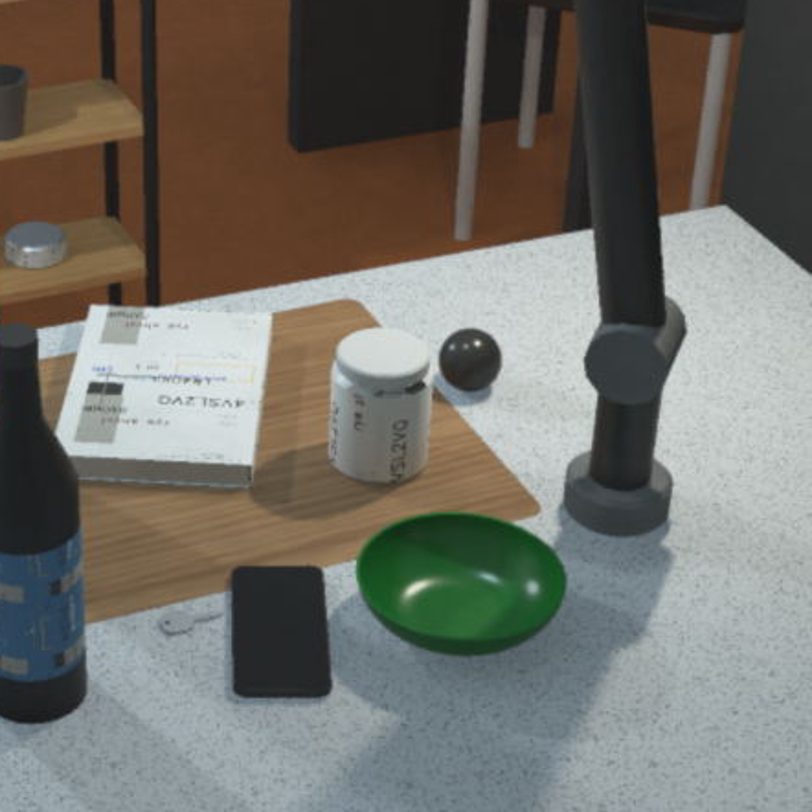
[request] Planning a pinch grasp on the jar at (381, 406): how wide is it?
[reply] Around 0.08m
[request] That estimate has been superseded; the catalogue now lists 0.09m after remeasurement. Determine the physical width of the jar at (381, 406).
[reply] 0.09m
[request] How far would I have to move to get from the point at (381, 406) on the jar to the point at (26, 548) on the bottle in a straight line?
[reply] Around 0.44m
